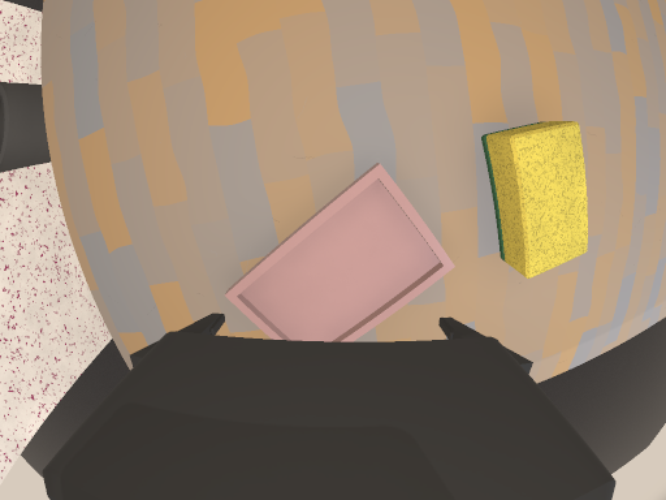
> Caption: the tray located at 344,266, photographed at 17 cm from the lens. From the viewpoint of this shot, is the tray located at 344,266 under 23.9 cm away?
Yep.
